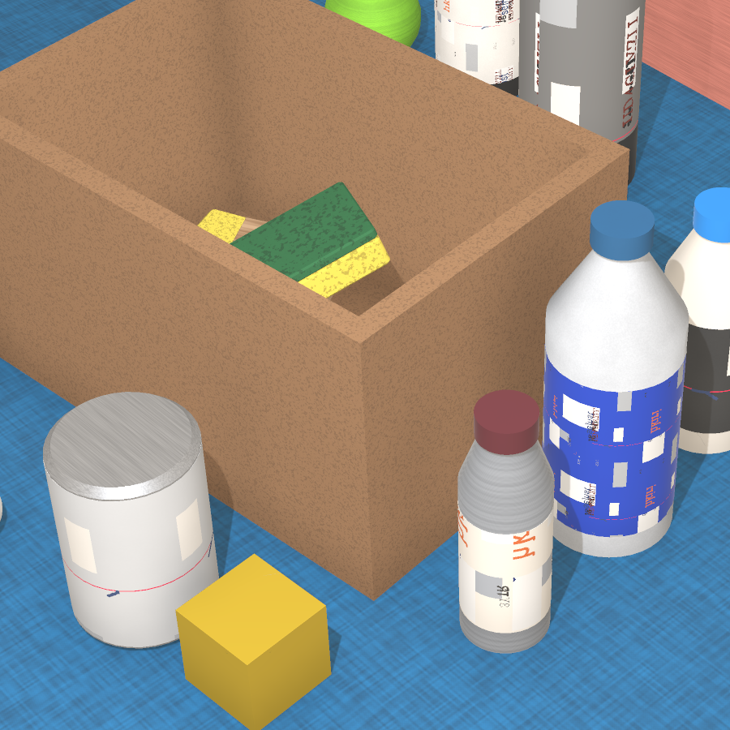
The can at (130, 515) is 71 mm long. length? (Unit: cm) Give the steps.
Real span = 7.1 cm, as given
There's nothing to calculate: the length is 7.1 cm.
